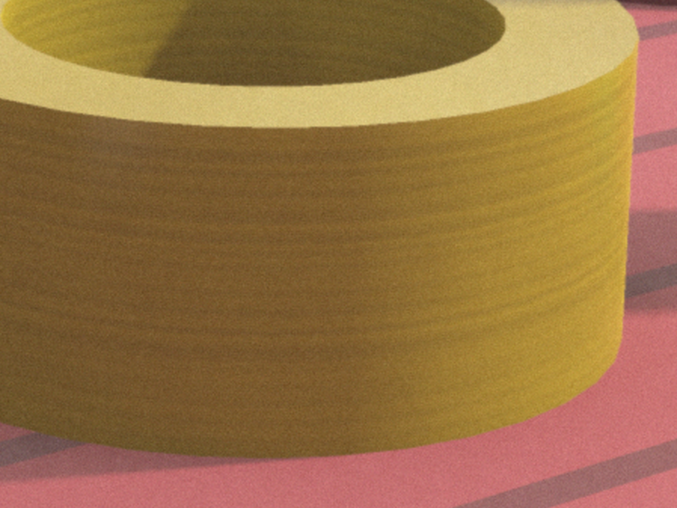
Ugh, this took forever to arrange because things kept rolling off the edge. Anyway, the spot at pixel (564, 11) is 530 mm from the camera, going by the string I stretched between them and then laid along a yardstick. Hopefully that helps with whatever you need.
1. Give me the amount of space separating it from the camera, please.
530 mm.
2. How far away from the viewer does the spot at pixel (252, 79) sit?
565 mm.
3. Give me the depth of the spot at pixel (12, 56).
498 mm.
